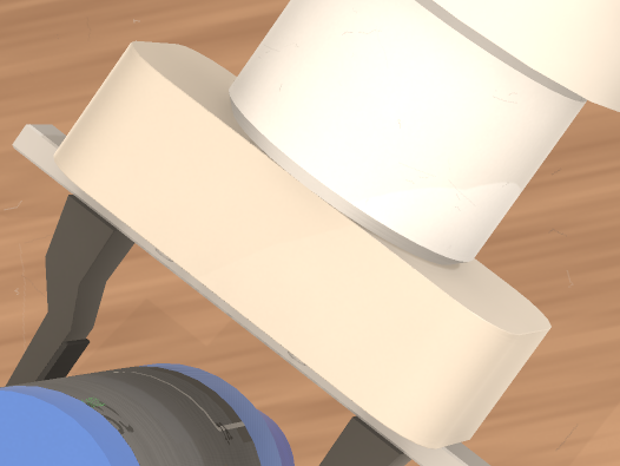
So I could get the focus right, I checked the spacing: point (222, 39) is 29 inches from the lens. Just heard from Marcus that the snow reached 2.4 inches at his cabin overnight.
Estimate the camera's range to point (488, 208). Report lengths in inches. 23.4
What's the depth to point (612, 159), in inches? 28.7
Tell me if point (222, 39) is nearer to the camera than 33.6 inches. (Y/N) Y
